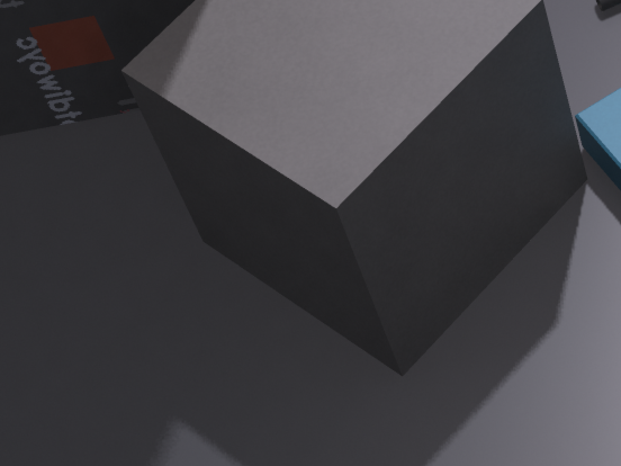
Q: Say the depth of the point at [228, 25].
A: That's 41.1 centimetres.
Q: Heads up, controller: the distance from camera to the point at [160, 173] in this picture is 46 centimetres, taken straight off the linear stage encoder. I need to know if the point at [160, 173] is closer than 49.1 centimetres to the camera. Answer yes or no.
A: Yes.
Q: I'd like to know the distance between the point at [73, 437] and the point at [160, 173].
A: I get 5.7 centimetres.
